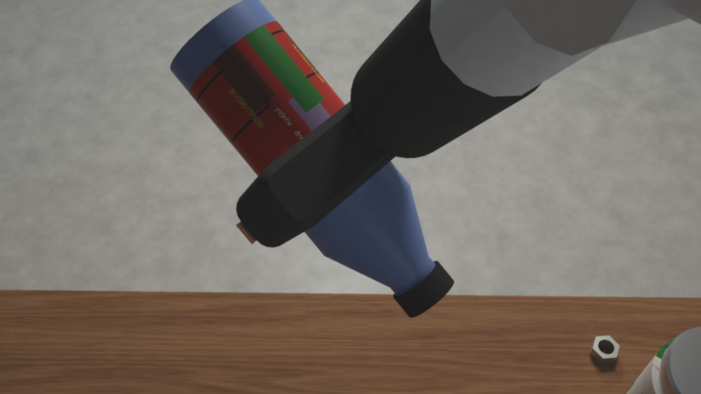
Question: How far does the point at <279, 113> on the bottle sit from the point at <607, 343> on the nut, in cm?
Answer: 38.2 cm.

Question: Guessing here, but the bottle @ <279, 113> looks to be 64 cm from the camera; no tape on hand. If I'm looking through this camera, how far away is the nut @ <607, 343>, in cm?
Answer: 58.6 cm.

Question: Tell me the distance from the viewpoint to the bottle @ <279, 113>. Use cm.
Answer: 33.8 cm.

